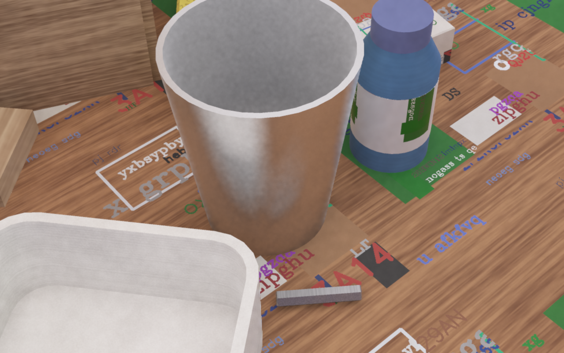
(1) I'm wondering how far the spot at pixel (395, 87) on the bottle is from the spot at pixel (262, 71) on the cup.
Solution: Approx. 67 mm.
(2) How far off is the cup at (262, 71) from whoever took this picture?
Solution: Approx. 424 mm.
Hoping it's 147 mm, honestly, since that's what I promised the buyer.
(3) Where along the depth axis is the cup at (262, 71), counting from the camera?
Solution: Approx. 424 mm.
